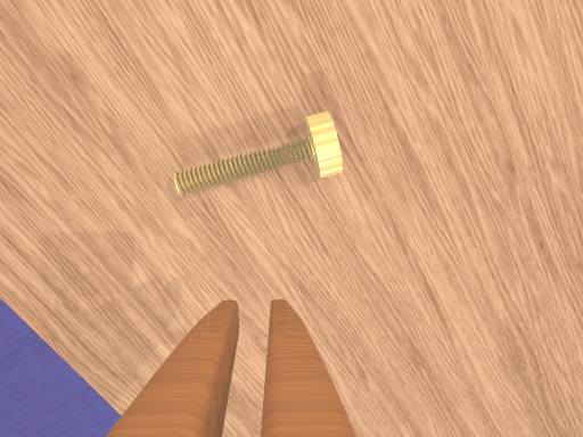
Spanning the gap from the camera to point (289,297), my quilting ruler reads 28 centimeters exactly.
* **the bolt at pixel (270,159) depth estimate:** 22 centimeters
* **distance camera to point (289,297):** 28 centimeters
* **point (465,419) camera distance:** 33 centimeters
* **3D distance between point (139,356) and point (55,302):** 8 centimeters
